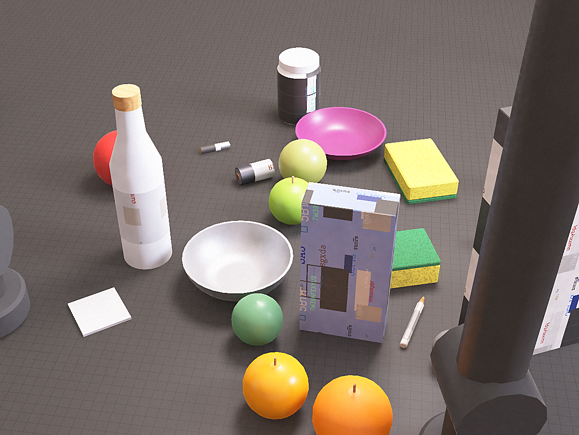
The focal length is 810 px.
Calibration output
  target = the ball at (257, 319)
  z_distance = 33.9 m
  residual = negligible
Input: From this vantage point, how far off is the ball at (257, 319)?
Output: About 33.9 inches, going by the photo. Is 33.9 m a typo?
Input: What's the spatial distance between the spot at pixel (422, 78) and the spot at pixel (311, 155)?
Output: I get 15.2 inches.
